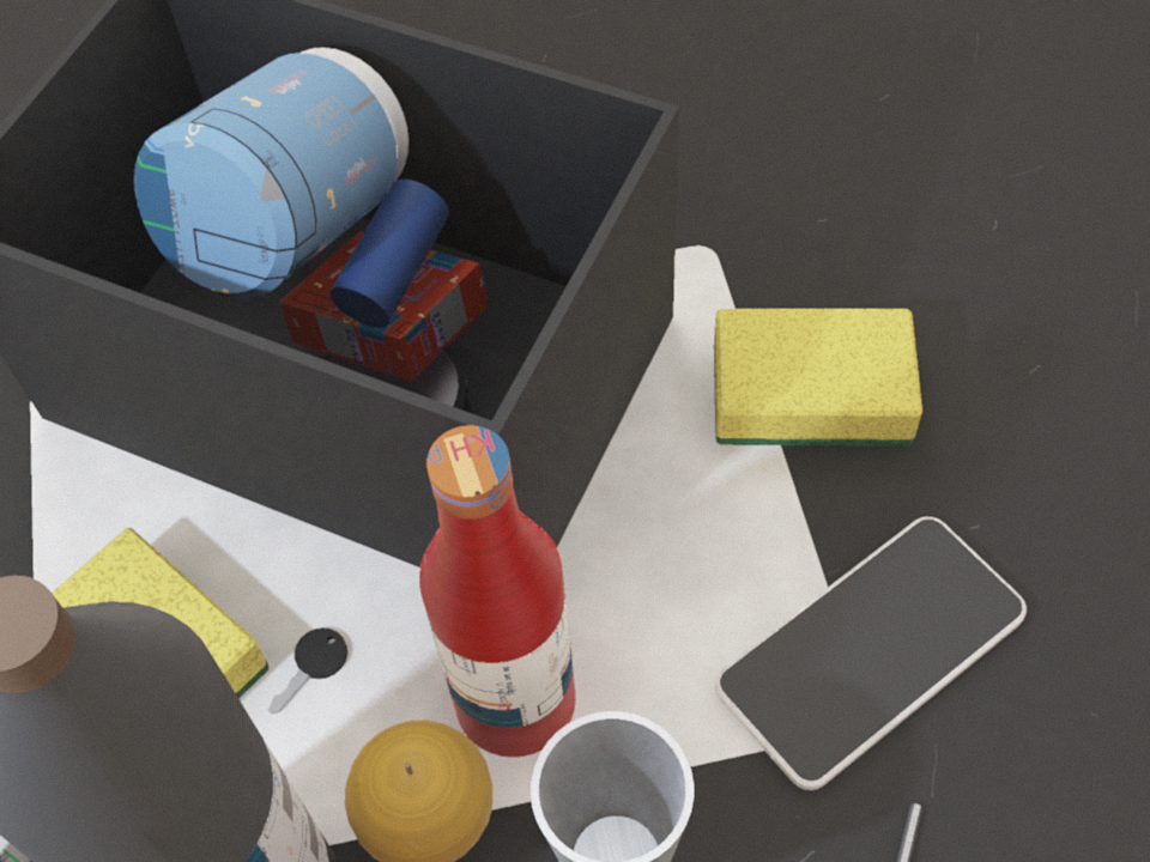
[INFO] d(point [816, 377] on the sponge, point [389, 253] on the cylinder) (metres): 0.233
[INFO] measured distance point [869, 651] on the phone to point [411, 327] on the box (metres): 0.281
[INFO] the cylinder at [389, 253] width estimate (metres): 0.032
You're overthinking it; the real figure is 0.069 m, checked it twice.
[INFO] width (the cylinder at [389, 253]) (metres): 0.069
